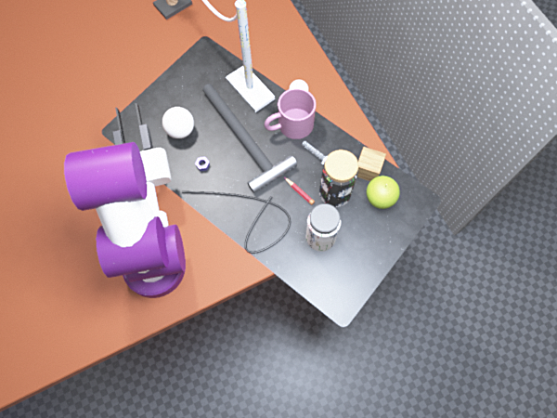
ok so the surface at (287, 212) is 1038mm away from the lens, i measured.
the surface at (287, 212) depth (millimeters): 1038
